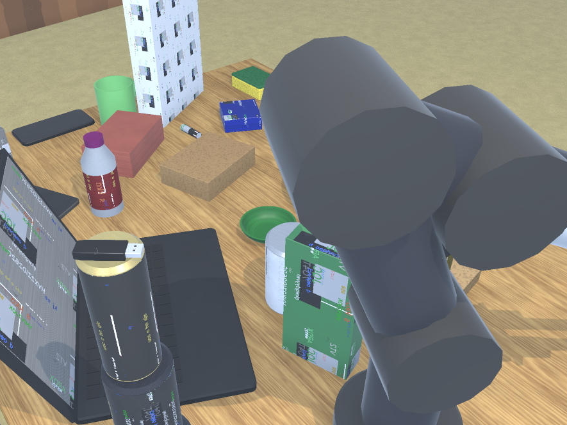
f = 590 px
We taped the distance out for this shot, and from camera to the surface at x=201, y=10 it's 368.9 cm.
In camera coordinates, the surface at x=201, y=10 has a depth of 368.9 cm.
